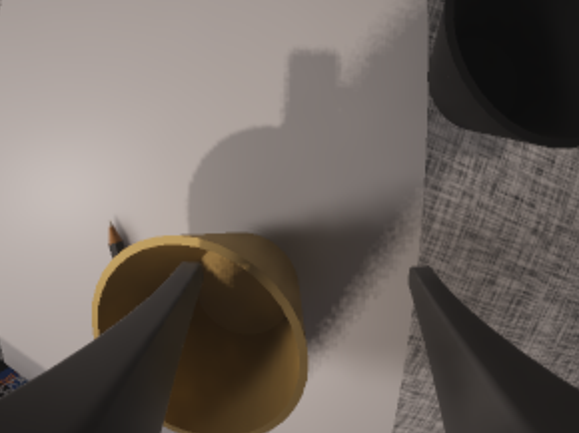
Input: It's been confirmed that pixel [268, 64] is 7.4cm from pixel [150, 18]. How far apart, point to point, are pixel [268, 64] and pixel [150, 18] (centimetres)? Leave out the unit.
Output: 7.4
